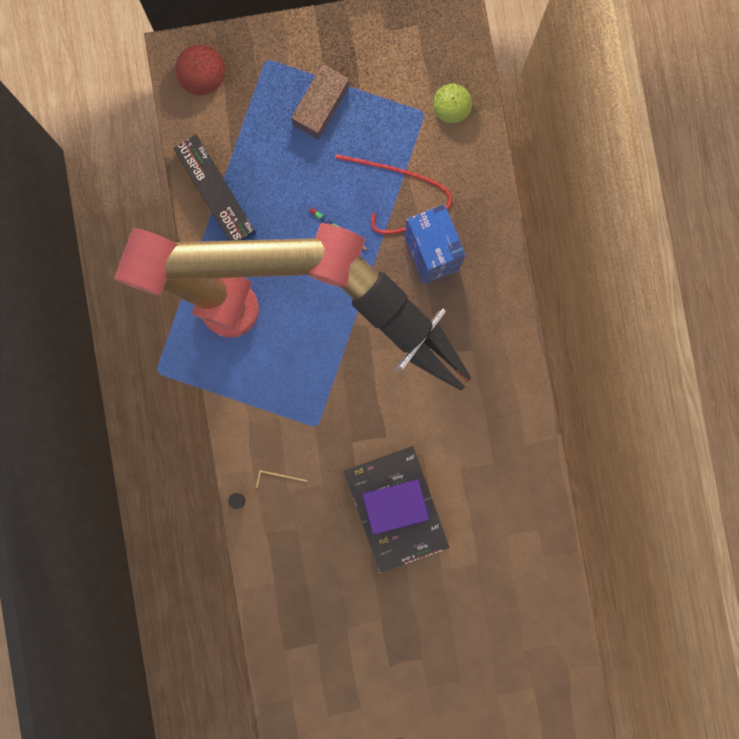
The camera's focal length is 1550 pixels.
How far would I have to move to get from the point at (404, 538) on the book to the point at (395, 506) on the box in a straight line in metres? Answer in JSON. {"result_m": 0.06}
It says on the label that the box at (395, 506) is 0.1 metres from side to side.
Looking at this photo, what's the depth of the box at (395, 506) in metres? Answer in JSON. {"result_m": 2.68}
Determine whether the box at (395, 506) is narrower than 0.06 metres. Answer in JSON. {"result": false}
